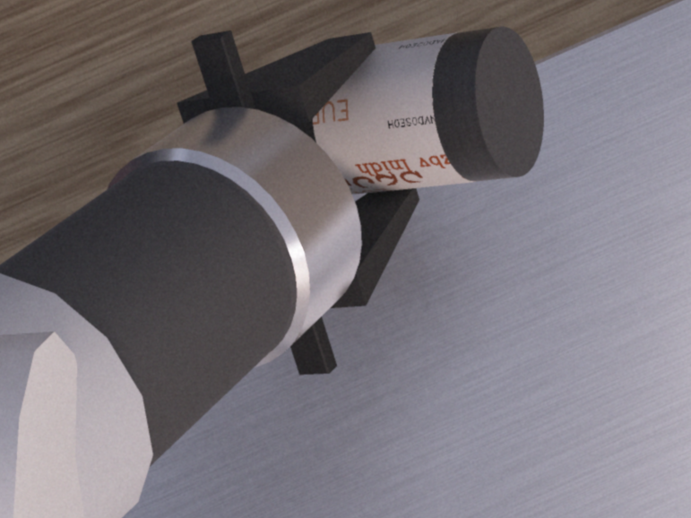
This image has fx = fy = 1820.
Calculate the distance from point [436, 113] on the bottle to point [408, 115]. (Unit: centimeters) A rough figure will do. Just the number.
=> 1
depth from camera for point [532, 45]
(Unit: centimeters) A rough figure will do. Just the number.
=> 156
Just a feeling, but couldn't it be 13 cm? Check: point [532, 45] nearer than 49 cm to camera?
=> Nope.
